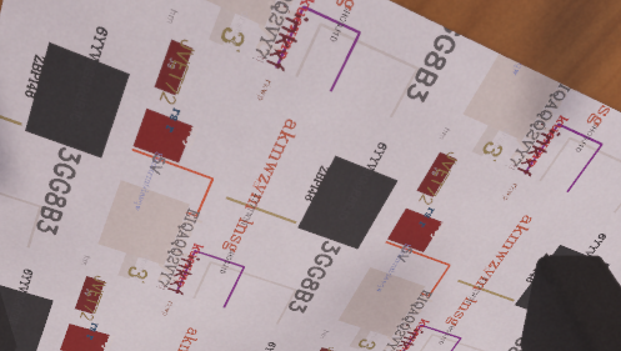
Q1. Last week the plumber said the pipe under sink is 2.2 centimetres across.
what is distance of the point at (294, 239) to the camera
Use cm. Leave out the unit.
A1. 15

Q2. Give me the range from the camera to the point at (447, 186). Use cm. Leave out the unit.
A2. 14.6

